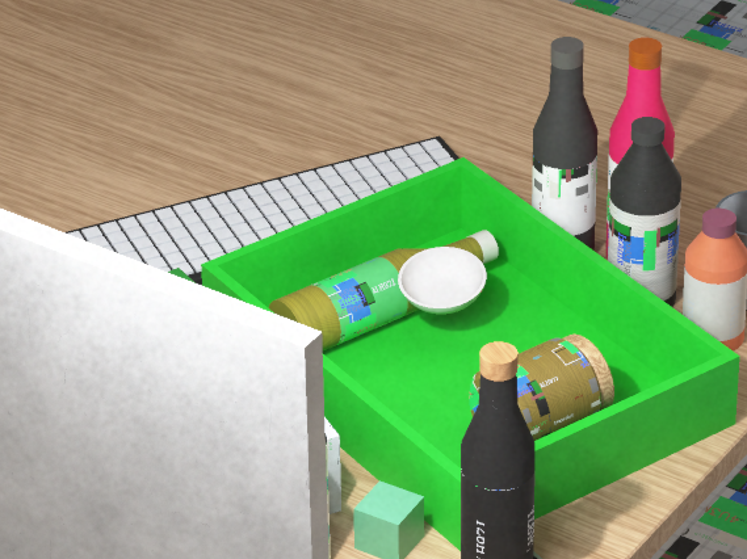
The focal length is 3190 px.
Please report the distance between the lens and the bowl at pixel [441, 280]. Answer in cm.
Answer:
294cm or so.
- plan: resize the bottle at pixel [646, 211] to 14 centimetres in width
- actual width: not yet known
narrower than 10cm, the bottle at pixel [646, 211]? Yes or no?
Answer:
yes
